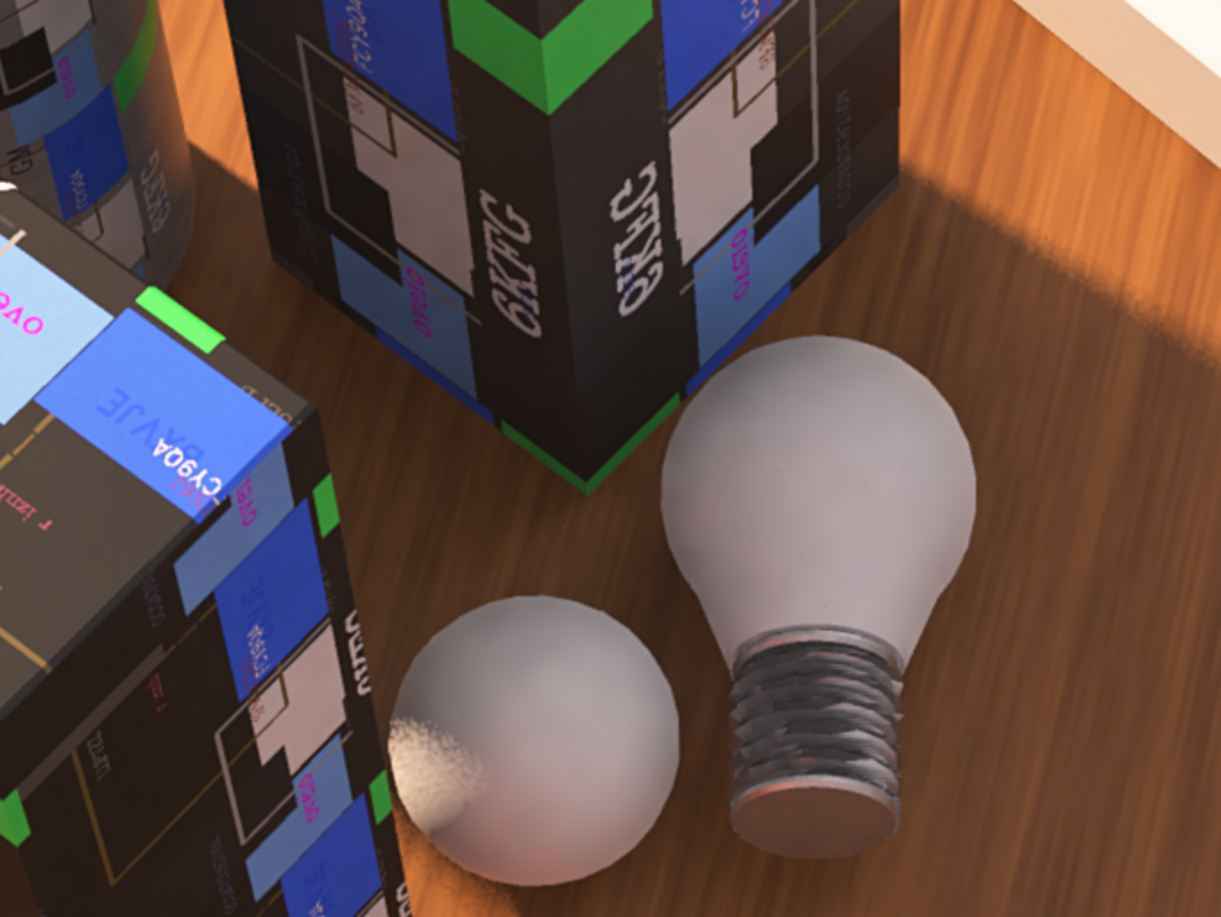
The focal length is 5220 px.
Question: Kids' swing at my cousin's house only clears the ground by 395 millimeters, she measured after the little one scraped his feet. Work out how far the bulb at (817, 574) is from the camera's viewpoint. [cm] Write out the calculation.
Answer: Real span ~ 7.6 cm
Edges: (736, 829), (856, 340)
Span in the image = sqrt((856 - 736)**2 + (829 - 340)**2) = 504 px
Depth = focal length * real span / span in the image = 5220 * 7.6 / 504 = 78.7 cm
